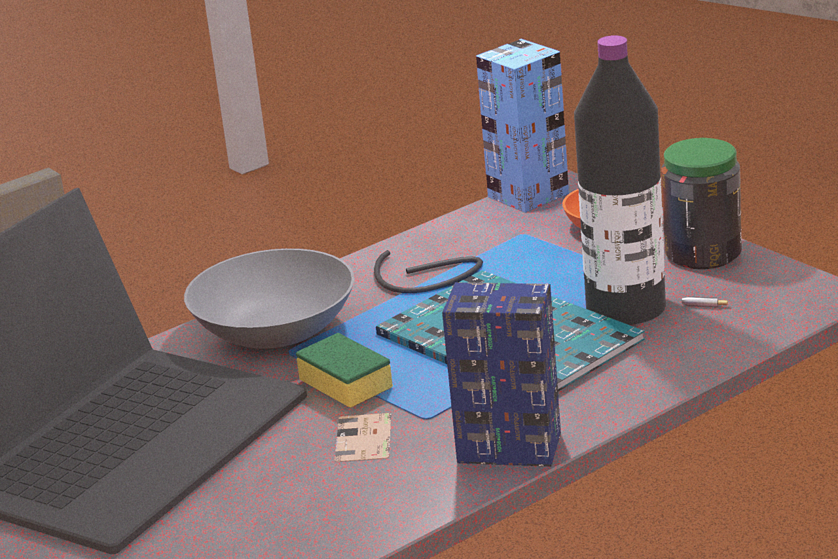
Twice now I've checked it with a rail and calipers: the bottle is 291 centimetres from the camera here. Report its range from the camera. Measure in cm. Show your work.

Depth = 291.0 cm, as given
So the depth is 291.0 cm.
